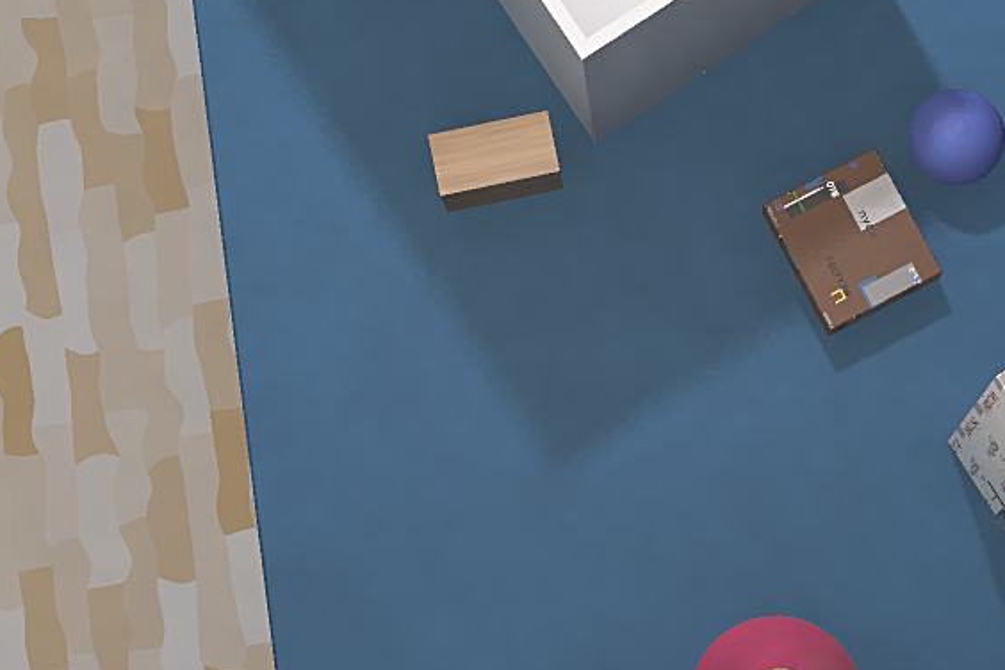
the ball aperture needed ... 0.05 meters.
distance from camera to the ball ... 1.81 meters.
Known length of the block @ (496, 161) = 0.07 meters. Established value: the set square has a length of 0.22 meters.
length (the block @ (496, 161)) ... 0.07 meters.
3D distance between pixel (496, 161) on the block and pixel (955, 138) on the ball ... 0.27 meters.
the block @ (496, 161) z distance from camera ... 1.85 meters.
